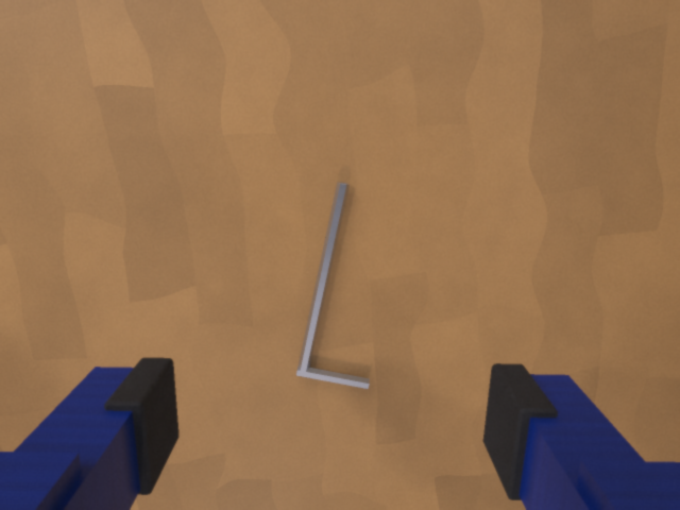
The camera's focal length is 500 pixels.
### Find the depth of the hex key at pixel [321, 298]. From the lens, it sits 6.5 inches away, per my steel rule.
6.5 inches.

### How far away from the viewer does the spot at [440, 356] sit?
6.9 inches.

